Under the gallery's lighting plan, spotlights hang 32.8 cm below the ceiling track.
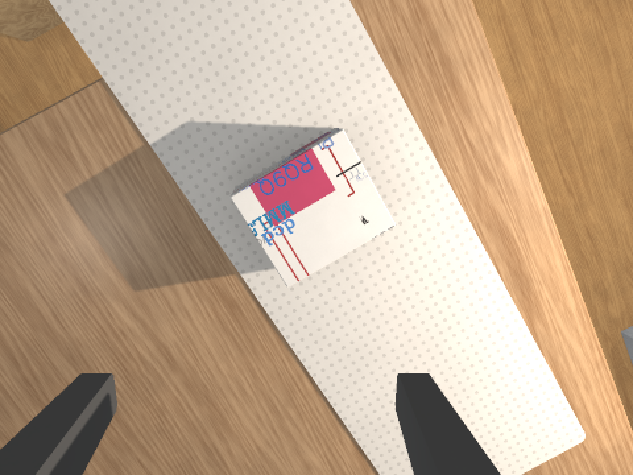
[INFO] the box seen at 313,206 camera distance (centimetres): 36.8
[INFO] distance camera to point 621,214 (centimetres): 133.3
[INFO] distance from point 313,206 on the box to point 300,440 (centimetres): 26.3
